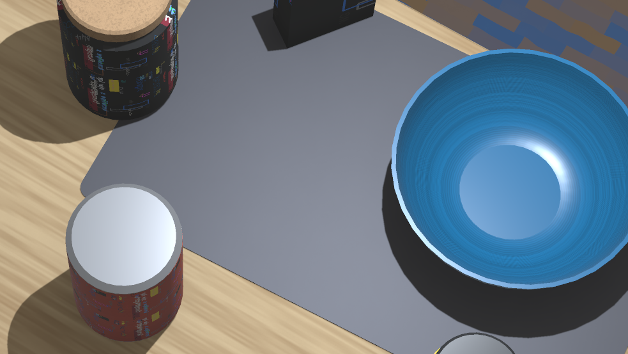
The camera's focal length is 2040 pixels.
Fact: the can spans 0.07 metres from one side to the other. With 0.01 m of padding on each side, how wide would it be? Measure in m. 0.09 m.
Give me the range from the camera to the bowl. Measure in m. About 1.39 m.
